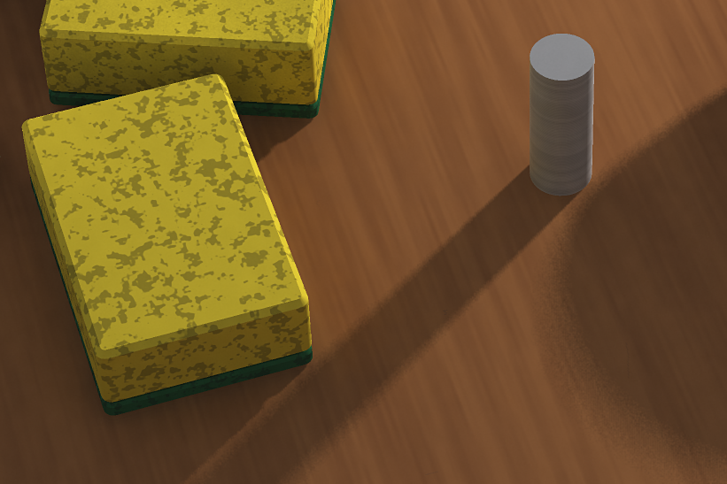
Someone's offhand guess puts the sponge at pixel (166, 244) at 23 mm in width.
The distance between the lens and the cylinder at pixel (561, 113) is 1083 mm.
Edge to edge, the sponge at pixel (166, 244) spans 71 mm.
